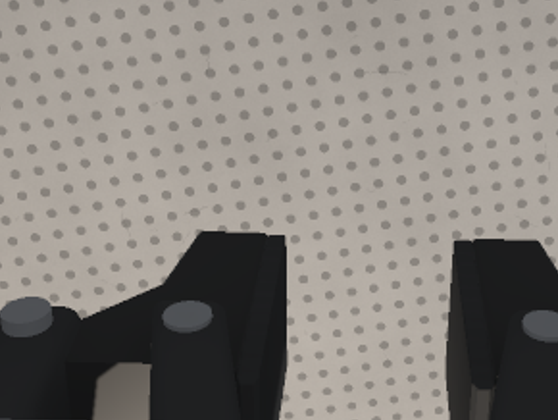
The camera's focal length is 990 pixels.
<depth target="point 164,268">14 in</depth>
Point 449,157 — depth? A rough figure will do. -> ~13 in
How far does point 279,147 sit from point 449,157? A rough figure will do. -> ~2 in
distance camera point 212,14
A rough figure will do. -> ~12 in
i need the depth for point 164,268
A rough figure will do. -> 14 in
